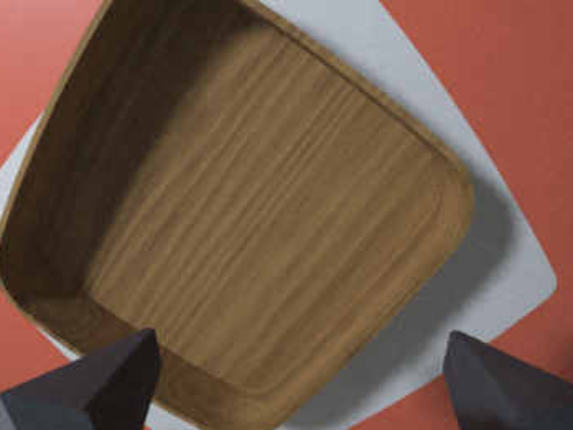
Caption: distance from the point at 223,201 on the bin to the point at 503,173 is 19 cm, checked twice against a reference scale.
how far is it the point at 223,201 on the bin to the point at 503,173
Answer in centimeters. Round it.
19 cm.
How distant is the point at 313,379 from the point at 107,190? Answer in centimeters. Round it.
19 cm.
